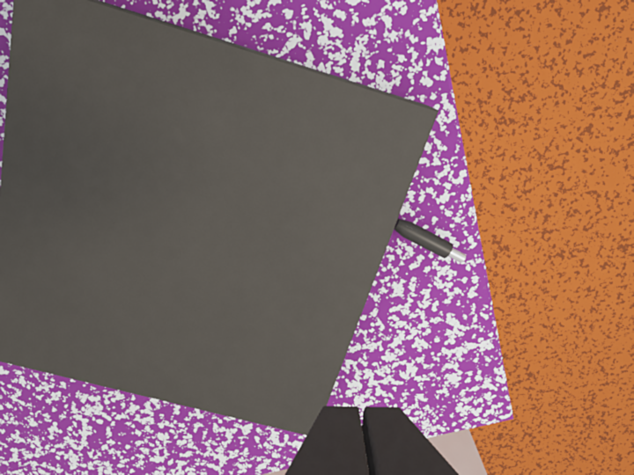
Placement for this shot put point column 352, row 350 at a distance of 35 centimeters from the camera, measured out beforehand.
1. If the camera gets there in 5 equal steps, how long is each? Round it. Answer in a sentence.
It works out to 7 centimeters.
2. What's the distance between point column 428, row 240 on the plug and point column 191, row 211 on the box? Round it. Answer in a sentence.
The direct distance between point column 428, row 240 on the plug and point column 191, row 211 on the box works out to 15 centimeters.
